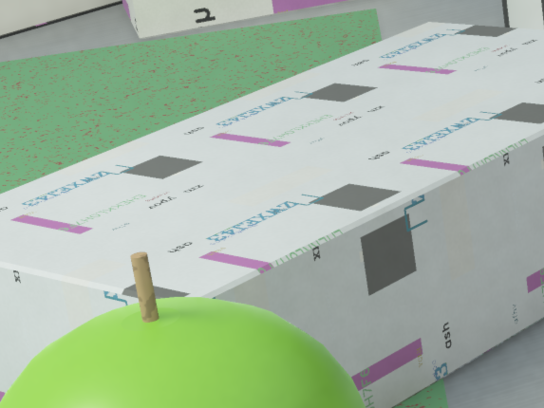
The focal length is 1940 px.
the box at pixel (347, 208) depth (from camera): 373 mm
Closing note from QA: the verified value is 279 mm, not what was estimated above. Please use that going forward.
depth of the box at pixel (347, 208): 279 mm
